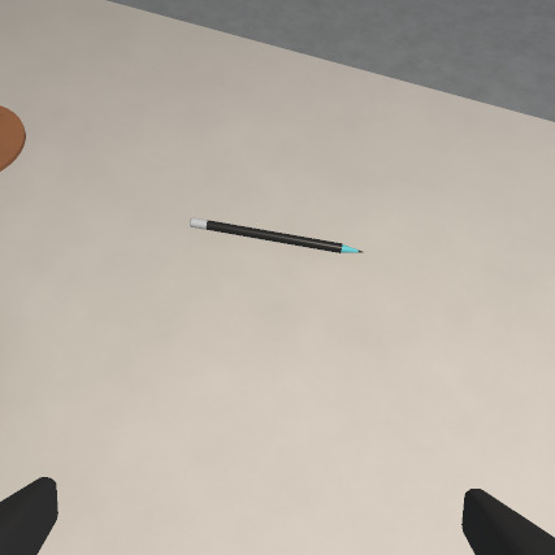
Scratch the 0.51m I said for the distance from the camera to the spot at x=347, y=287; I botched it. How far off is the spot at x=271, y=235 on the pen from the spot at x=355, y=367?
about 0.111m

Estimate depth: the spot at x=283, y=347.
about 0.359m

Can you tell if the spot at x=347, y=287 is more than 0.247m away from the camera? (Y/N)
Y

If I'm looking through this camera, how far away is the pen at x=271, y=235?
about 0.4m

